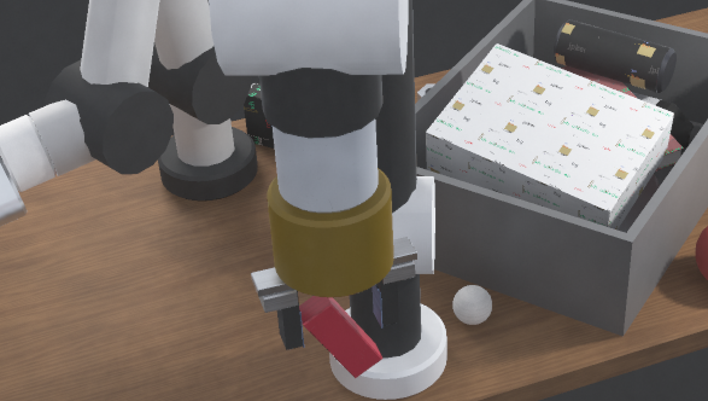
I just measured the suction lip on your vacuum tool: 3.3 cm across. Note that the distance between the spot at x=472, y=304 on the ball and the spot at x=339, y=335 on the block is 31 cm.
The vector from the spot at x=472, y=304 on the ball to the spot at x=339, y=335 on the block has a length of 31 cm.
